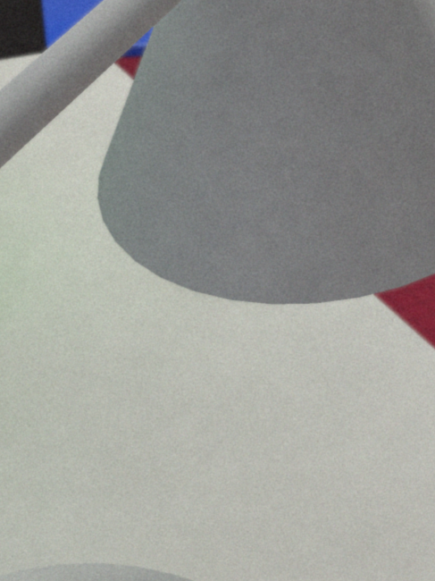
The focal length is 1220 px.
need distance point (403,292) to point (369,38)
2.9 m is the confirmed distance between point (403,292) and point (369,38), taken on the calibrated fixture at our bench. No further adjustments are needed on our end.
2.9 m
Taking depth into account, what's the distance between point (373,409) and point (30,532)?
0.209 m
